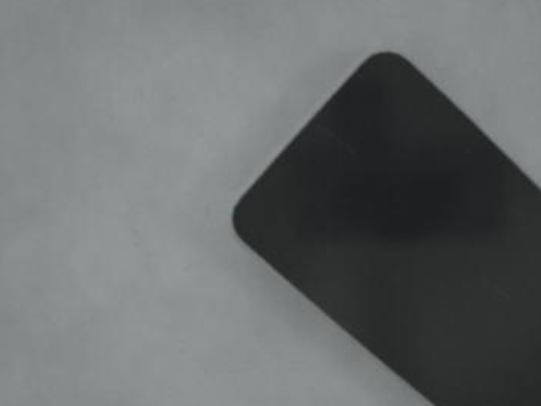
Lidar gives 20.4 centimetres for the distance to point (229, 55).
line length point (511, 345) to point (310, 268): 8.1 centimetres.
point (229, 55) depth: 20.4 centimetres.
